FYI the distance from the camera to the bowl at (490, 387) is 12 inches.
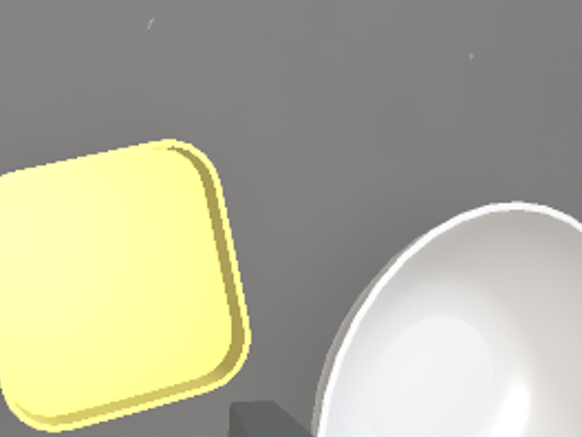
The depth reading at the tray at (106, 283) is 10 inches.
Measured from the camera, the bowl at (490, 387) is 12 inches away.
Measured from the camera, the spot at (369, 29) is 11 inches away.
